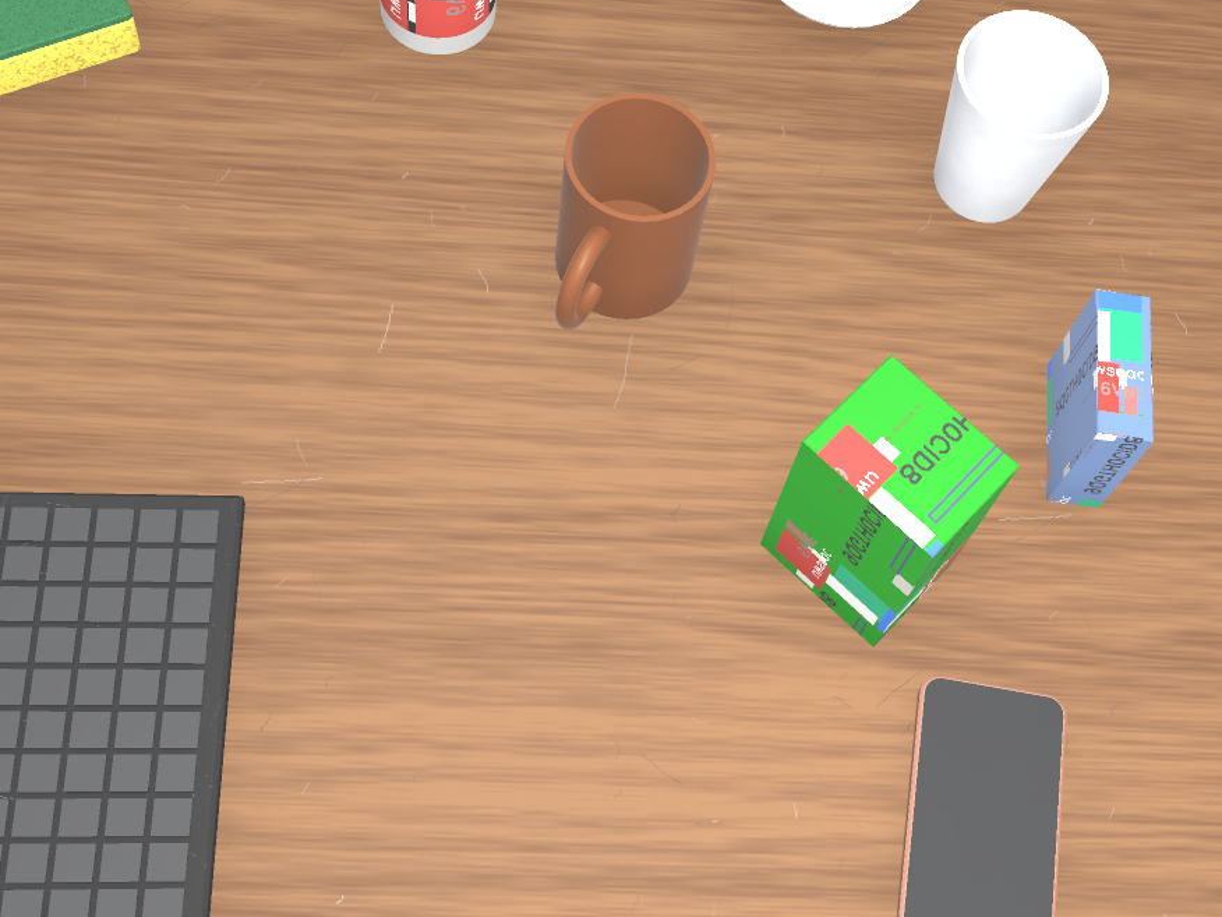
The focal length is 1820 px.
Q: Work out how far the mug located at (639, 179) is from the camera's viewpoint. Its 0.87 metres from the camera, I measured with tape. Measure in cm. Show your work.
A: Distance = 87.0 cm (your figure)
Answer: 87.0 cm
